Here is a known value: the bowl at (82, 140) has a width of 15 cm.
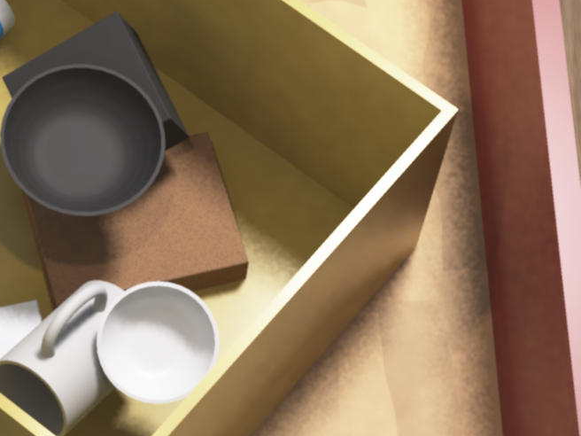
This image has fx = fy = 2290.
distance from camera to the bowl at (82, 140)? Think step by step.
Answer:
Physical size = 15.0 cm (your figure)
Edge pixels: (6, 165), (158, 114)
Size in the image = √((158 − 6)² + (165 − 114)²) = 160 px
Distance from the camera = focal length × physical size ÷ size in the image = 2290 × 15.0 ÷ 160 = 214.7 cm
